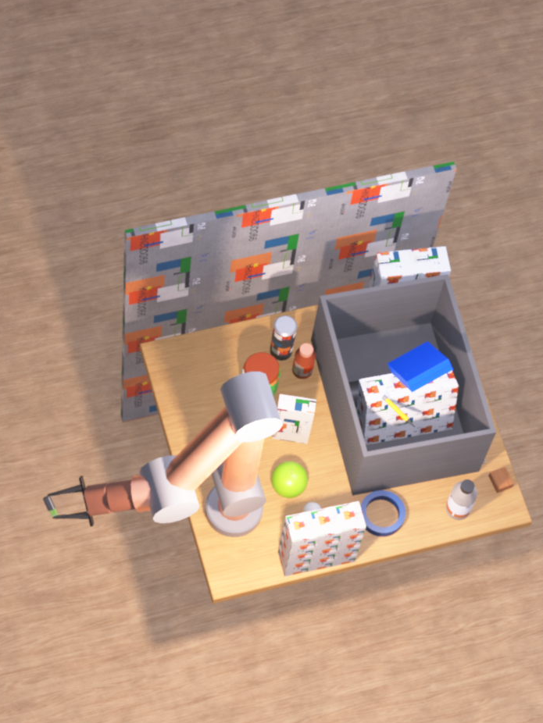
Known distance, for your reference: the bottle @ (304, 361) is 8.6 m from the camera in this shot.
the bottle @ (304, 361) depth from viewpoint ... 8.6 m
